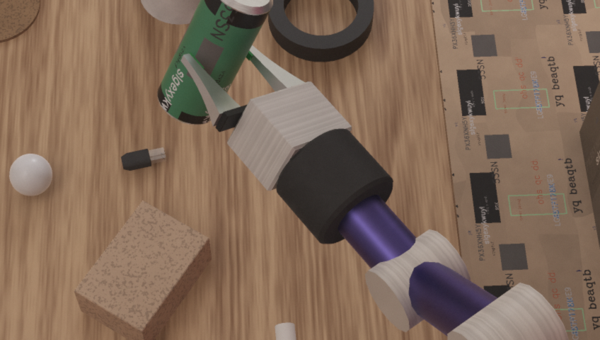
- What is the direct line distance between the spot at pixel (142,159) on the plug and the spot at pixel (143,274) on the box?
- 0.14 m.
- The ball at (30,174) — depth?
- 1.2 m.
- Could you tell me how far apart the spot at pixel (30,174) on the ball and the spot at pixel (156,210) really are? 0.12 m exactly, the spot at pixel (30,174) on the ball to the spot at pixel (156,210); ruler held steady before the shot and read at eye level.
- 0.12 m.
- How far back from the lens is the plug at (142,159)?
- 1.17 m.
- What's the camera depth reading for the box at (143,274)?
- 1.08 m.
